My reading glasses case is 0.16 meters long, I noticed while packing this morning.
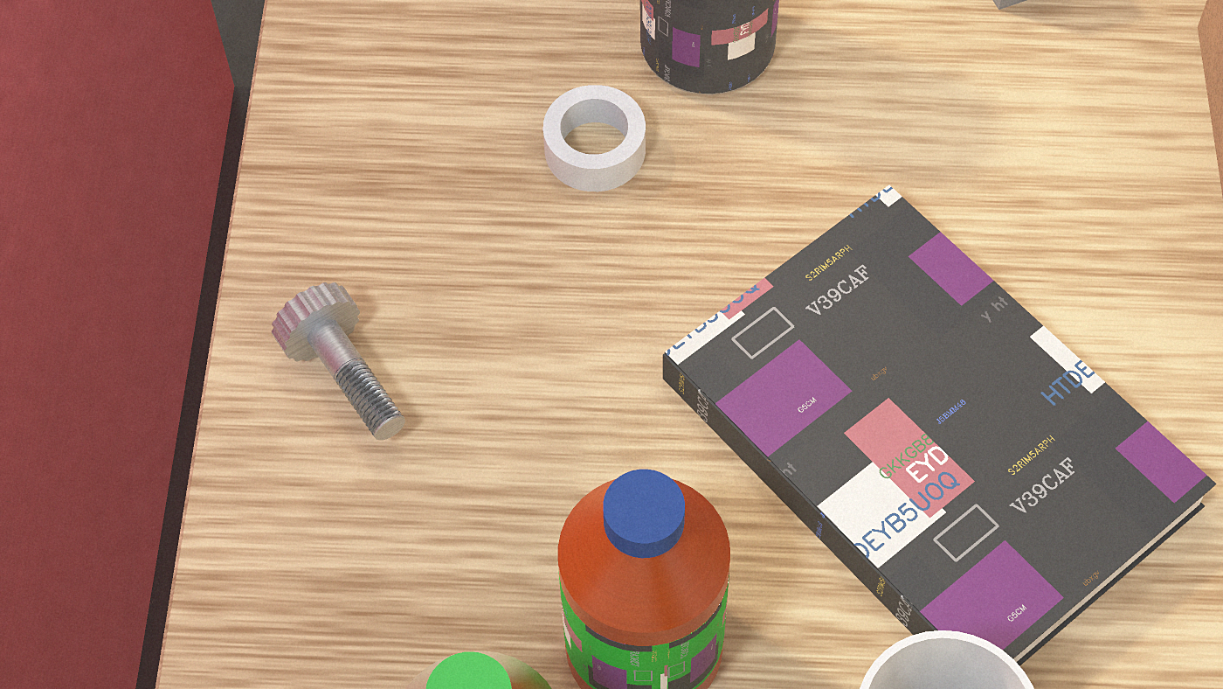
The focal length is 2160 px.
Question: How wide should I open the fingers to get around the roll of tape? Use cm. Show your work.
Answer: Distance ≈ 101.0 cm
Endpoints: (543, 138), (645, 138)
Apparent size = 645 - 543 = 102 px
Actual size = distance · apparent size / focal length = 101.0 · 102 / 2160 = 4.8 cm
